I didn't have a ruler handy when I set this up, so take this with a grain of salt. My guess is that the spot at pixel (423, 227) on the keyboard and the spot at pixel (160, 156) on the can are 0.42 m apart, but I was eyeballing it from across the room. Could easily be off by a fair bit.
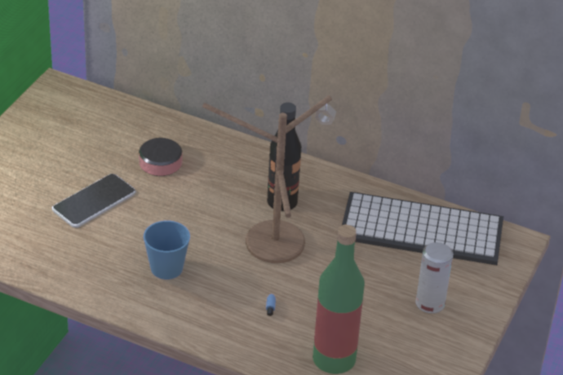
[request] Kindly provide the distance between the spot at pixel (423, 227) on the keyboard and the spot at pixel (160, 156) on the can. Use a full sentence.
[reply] The Euclidean distance from the spot at pixel (423, 227) on the keyboard to the spot at pixel (160, 156) on the can measures 0.53 m.
